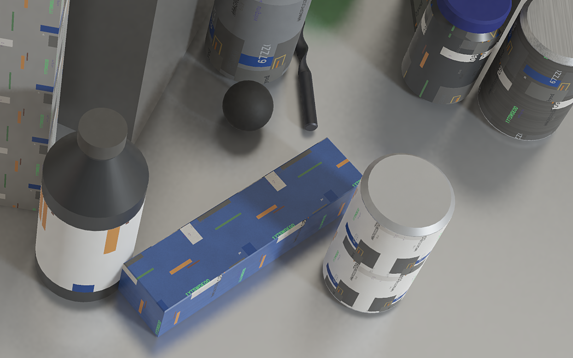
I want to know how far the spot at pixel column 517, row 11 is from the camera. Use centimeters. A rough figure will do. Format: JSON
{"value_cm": 116}
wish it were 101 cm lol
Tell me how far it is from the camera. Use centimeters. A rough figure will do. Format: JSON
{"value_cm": 116}
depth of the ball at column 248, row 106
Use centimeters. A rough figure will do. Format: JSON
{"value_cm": 100}
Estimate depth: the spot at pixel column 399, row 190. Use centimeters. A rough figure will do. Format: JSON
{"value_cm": 88}
